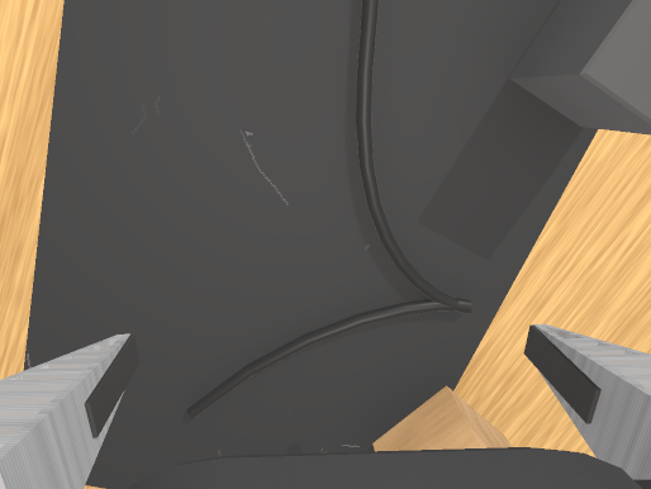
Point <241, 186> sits 6.2 in from the camera.
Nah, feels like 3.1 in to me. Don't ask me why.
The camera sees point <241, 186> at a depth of 6.2 in.
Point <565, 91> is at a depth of 5.4 in.
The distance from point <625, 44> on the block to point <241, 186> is 5.3 in.
